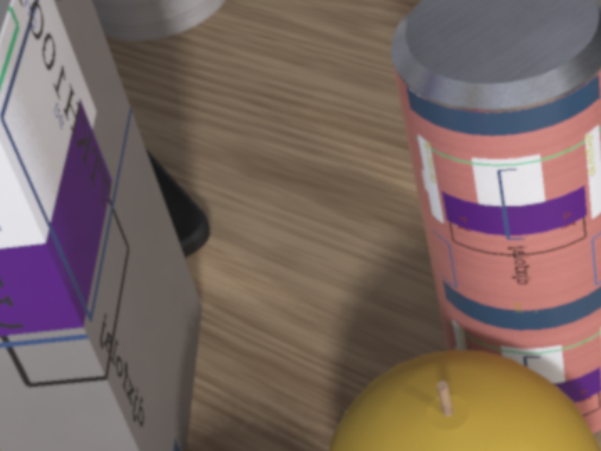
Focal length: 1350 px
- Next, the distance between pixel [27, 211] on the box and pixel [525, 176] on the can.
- ~11.5 cm
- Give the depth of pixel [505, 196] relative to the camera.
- ~32.1 cm
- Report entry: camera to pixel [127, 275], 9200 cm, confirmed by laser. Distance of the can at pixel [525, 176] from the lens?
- ~31.6 cm
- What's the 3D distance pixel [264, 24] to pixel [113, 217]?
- ~22 cm
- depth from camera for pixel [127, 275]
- It looks closer to 37.3 cm, so I'd double-check that 9200 cm.
